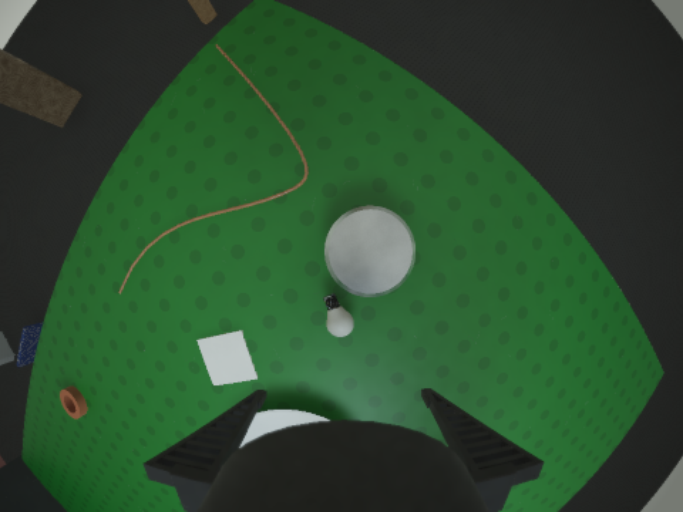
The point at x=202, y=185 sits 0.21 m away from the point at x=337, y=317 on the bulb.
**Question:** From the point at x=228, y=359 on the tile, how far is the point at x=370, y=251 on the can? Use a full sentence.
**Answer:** From the point at x=228, y=359 on the tile to the point at x=370, y=251 on the can it is 0.201 m.

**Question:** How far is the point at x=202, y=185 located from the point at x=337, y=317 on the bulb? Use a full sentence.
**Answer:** Going straight from the point at x=337, y=317 on the bulb to the point at x=202, y=185 covers 0.21 m.

